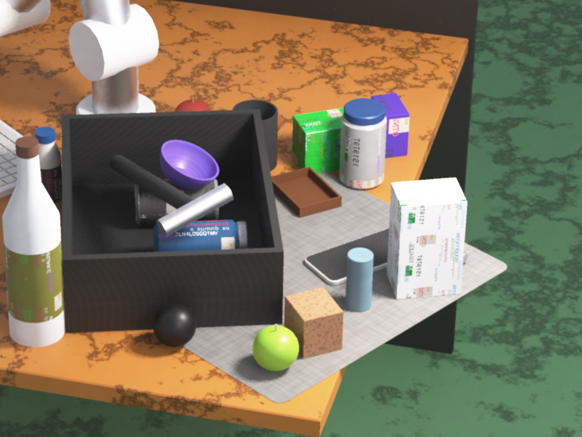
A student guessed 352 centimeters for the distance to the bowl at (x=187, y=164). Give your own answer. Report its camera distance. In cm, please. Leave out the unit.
315
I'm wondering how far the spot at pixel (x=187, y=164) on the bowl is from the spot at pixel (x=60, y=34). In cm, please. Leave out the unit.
63
